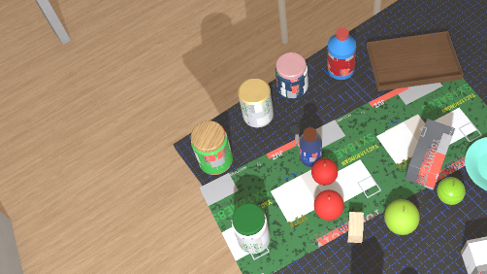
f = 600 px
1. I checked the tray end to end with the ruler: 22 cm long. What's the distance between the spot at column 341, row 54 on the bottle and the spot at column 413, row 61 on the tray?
22 cm
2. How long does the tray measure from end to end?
22 cm
